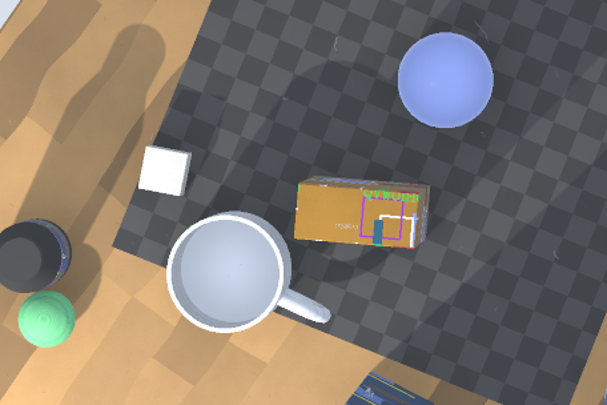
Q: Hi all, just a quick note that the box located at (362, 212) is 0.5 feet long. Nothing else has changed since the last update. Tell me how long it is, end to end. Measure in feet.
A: 0.5 feet
